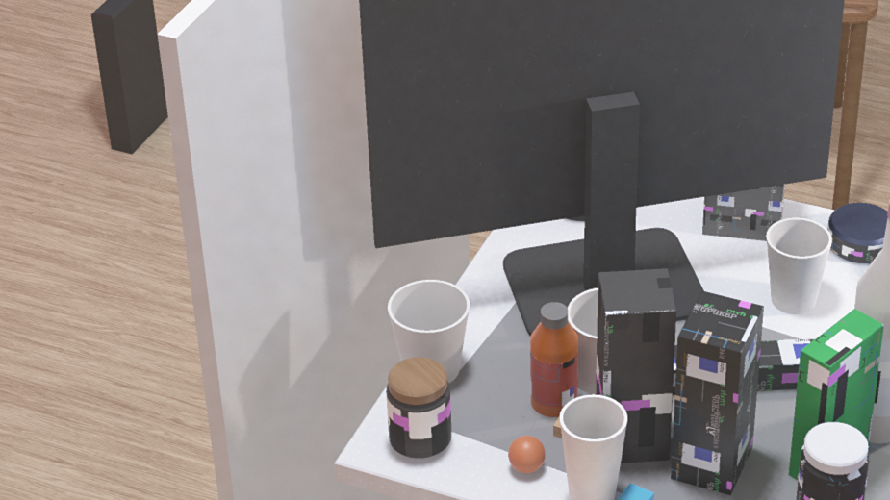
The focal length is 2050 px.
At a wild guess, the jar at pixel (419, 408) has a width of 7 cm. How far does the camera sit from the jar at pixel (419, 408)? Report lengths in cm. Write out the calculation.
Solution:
Actual size ≈ 6.7 cm
Endpoints: (387, 409), (450, 405)
Apparent size = √((450 - 387)² + (409 - 405)²) = 63 px
Depth = focal length · actual size / apparent size = 2050 · 6.7 / 63 = 218.0 cm
